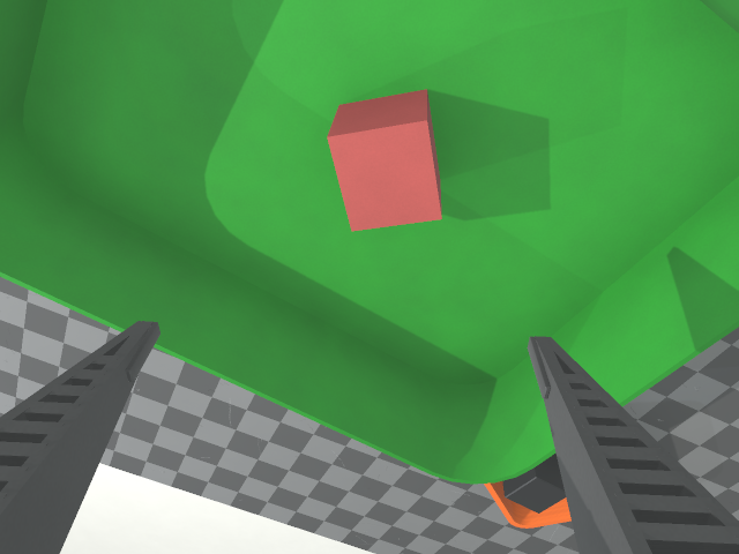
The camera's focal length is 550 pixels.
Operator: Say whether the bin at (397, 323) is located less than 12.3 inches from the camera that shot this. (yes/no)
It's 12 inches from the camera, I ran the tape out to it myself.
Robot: yes
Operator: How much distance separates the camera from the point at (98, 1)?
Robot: 8.6 inches
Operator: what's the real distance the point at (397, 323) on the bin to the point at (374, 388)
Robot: 1.5 inches
